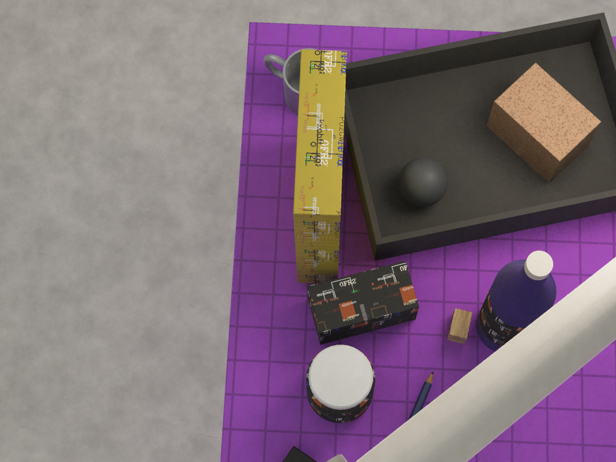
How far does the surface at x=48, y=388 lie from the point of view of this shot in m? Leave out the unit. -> 2.7
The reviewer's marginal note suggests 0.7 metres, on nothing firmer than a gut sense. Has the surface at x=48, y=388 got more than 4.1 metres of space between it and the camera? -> No
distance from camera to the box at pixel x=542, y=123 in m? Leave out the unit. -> 1.8
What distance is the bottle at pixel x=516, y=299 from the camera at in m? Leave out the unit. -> 1.6
